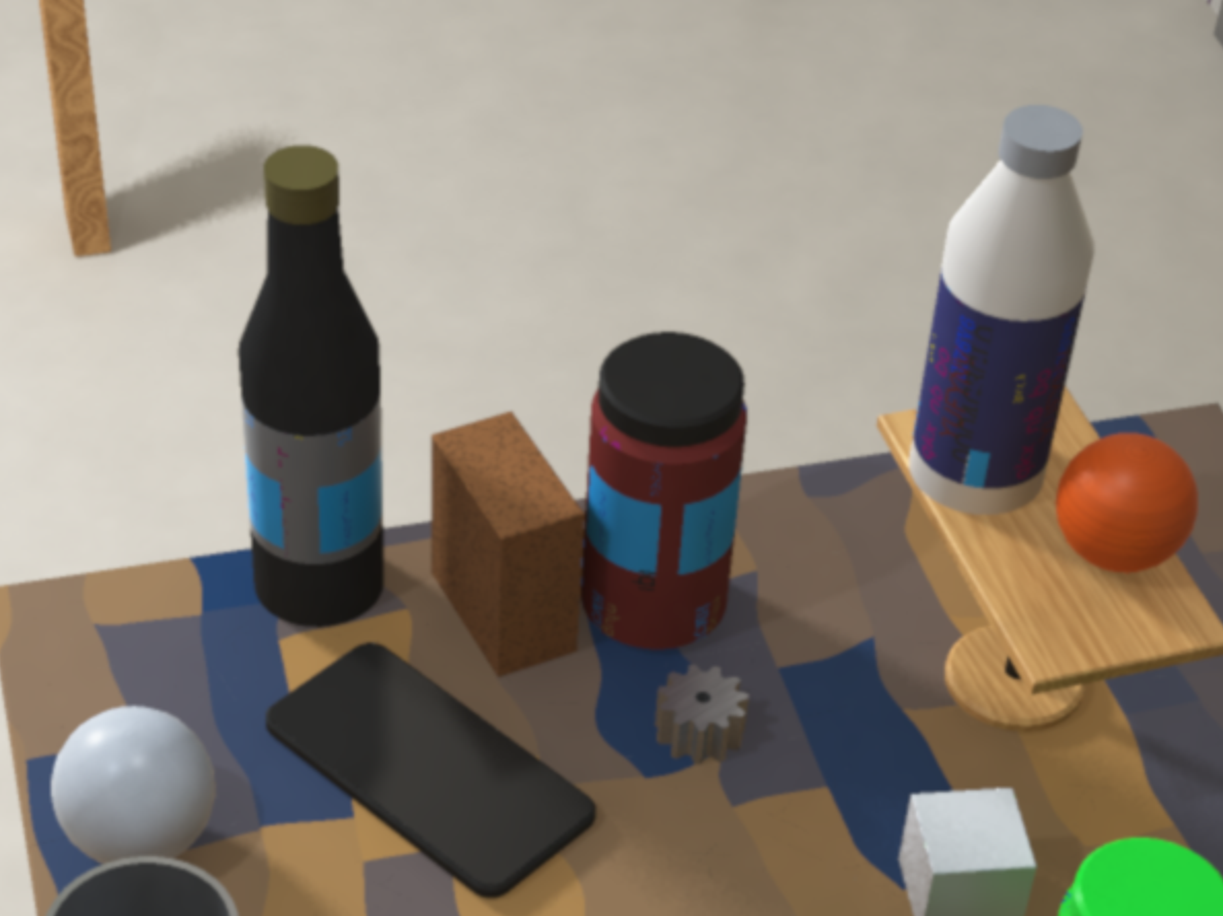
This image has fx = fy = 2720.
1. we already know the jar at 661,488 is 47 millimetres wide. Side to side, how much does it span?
47 millimetres
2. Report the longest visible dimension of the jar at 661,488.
~104 millimetres
